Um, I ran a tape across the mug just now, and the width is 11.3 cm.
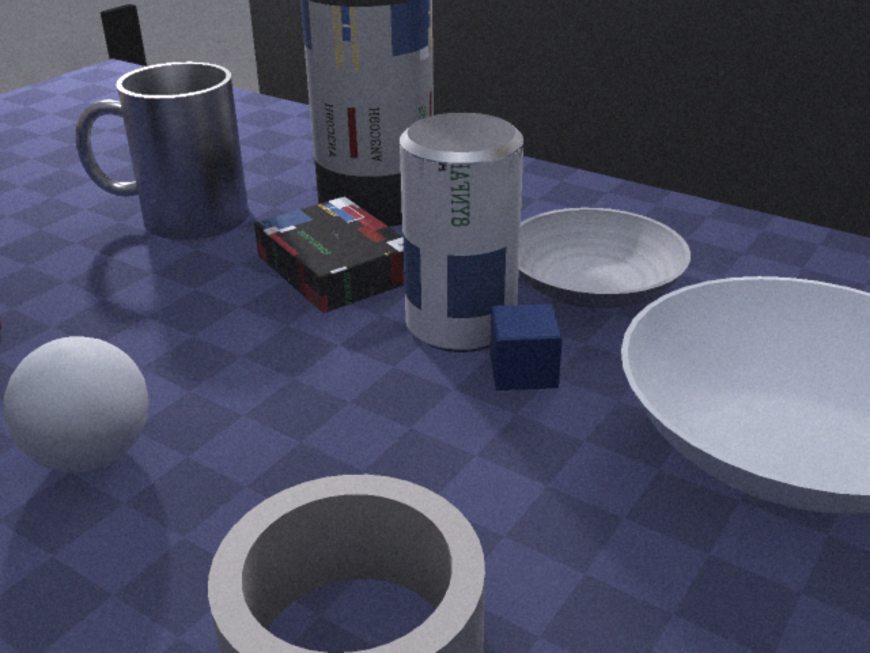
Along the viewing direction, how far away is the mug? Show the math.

Physical size ~ 11.3 cm (your figure)
Edges: (82, 164), (240, 143)
Size in the image = sqrt((240 - 82)**2 + (164 - 143)**2) = 159 px
Focal length ~ 950 px
Depth = focal length * physical size / size in the image = 950 * 11.3 / 159 = 67.5 cm
